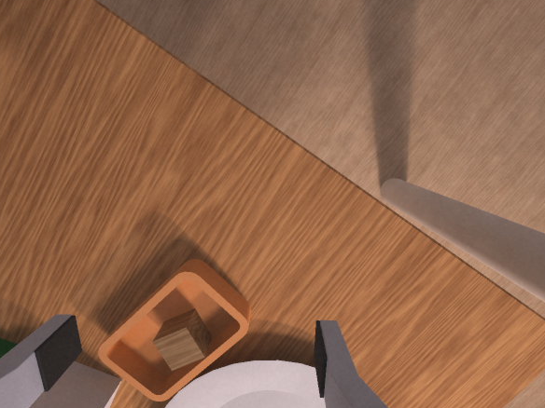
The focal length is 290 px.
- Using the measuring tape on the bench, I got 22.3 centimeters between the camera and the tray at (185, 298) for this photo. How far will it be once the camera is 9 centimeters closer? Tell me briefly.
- That comes to 13.3 centimeters.
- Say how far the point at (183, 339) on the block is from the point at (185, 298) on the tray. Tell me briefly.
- Straight line: 3 centimeters.
